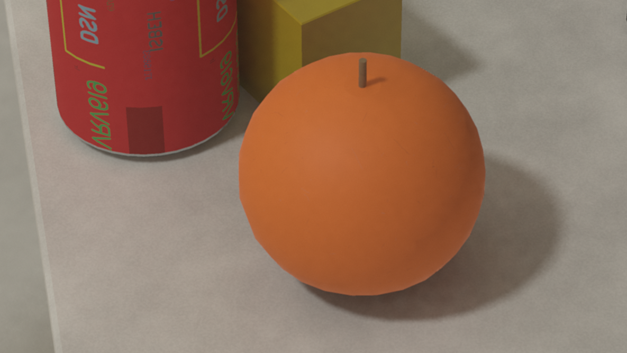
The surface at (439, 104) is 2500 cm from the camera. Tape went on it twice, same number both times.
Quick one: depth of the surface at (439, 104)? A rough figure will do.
That 2500 cm doesn't fit this picture. I'd estimate 70 cm.
